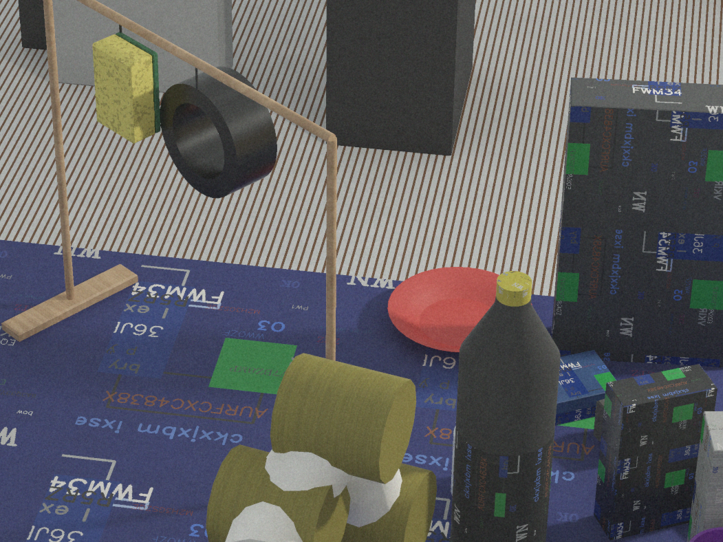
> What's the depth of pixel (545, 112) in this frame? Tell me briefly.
About 4.01m from the camera.
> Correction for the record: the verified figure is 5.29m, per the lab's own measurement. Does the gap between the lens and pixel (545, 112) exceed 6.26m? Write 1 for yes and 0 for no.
0
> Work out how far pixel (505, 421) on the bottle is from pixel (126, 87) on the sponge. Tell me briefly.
Straight line: 0.63m.
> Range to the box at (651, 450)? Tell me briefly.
That's 2.7m.
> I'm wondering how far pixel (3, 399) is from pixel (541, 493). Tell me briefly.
0.77m
